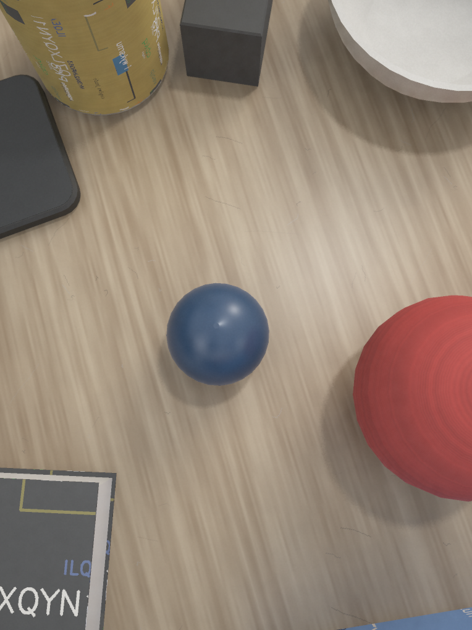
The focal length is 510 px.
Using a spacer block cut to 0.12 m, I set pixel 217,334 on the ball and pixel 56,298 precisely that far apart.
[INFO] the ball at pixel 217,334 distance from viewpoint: 0.254 m
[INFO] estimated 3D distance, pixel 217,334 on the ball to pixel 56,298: 0.12 m
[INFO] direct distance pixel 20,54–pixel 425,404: 0.337 m
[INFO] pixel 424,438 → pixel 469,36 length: 0.281 m
